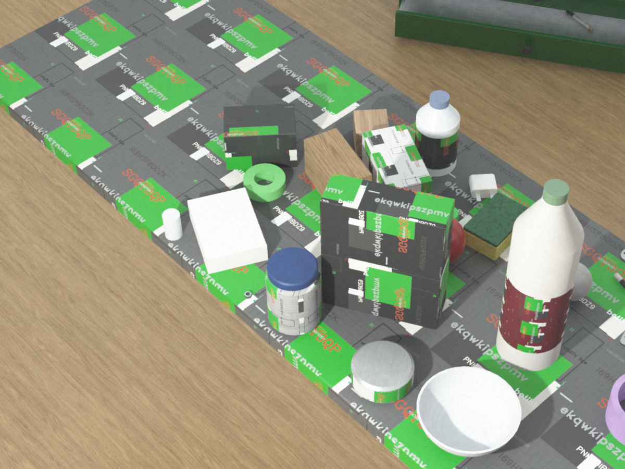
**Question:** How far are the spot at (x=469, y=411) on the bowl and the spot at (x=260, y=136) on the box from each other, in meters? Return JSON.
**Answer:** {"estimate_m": 0.55}

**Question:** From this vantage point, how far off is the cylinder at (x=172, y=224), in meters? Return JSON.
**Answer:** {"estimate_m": 1.82}

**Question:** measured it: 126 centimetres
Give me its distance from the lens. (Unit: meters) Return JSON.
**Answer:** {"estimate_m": 1.26}

